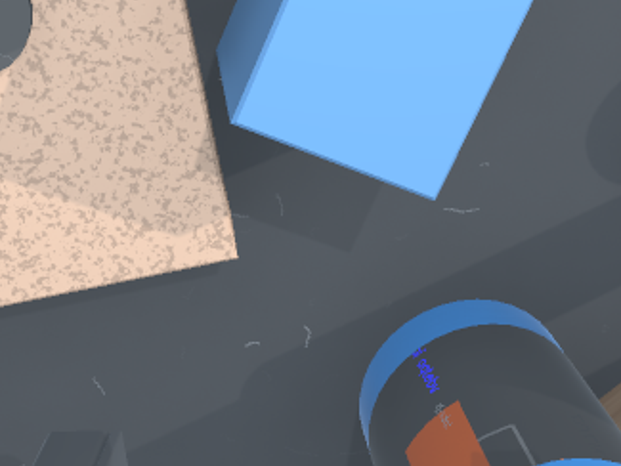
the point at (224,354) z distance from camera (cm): 28
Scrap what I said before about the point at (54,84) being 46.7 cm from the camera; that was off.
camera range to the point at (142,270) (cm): 24
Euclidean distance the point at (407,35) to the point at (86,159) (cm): 8
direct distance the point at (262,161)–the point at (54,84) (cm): 5.8
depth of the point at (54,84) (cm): 22.1
